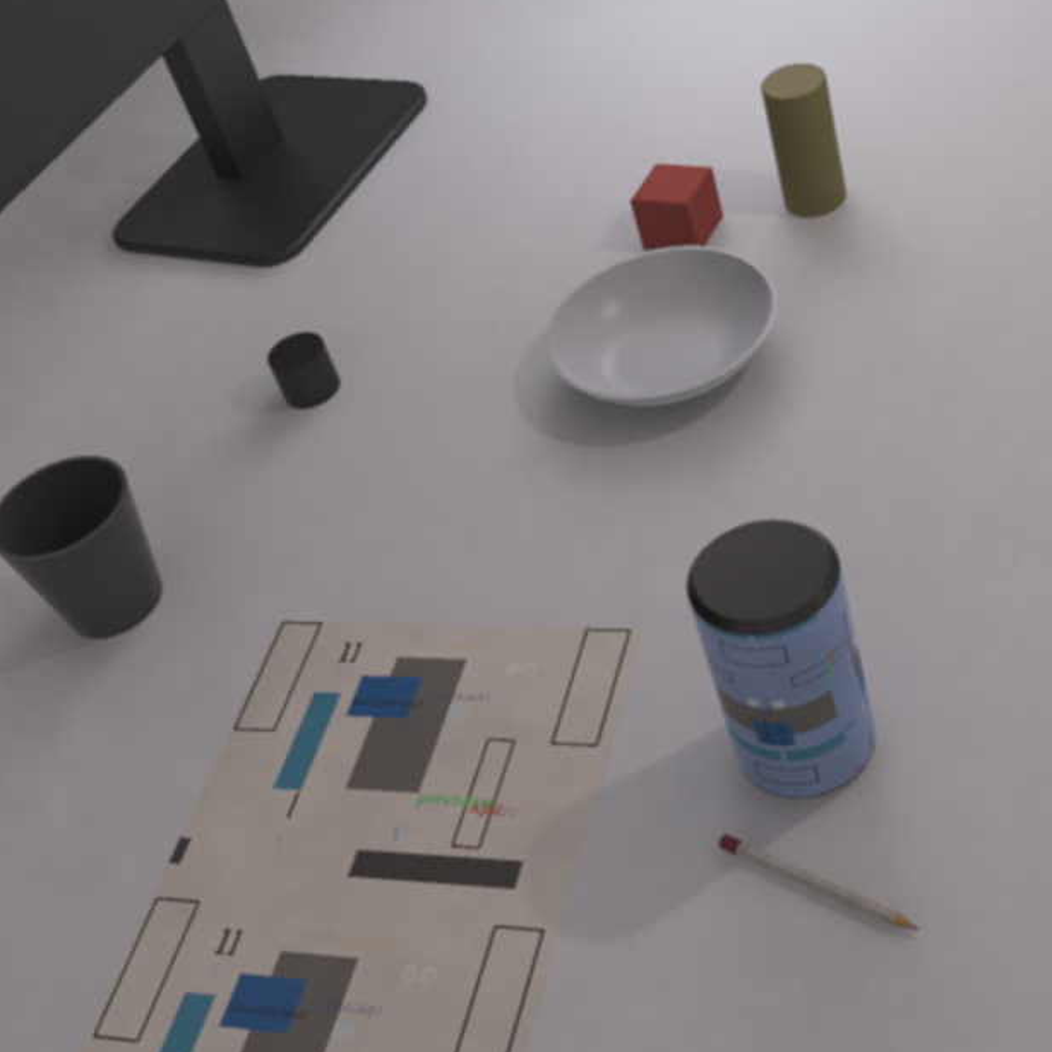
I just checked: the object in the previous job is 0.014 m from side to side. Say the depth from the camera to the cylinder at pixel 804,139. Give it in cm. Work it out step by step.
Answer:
True size ≈ 3.8 cm
Edge pixels: (772, 145), (835, 134)
Size in the image = √((835 − 772)² + (145 − 134)²) = 64 px
Focal length ≈ 1810 px
Depth = focal length × true size / size in the image = 1810 × 3.8 / 64 = 107.5 cm
